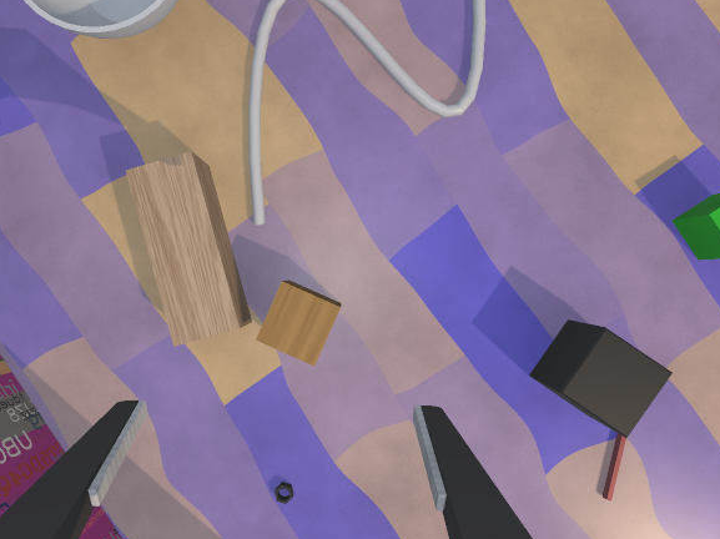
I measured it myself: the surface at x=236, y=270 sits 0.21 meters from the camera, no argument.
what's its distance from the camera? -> 0.21 meters
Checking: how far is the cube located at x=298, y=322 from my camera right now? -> 0.187 meters
